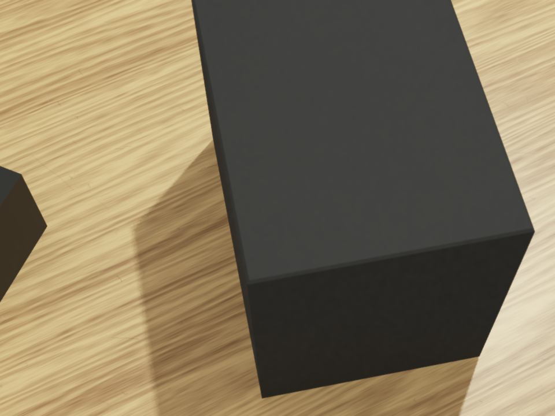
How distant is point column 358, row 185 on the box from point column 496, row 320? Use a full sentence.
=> Point column 358, row 185 on the box and point column 496, row 320 are 11.3 cm apart.
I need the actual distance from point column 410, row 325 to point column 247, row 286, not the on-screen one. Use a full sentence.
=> The segment joining point column 410, row 325 and point column 247, row 286 has a length of 7.2 cm.
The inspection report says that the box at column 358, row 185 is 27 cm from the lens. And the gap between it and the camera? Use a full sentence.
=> The z-distance from the camera to the box at column 358, row 185 is 27 cm.
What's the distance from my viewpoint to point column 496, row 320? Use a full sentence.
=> The distance from the camera to point column 496, row 320 is 35.5 cm.
